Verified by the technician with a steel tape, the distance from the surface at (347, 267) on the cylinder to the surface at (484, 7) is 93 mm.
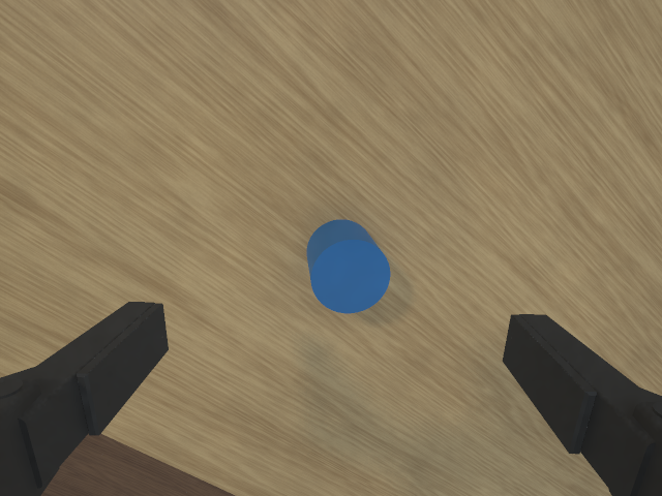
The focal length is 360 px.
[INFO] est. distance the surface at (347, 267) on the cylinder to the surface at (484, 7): 93 mm
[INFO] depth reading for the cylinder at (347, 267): 112 mm
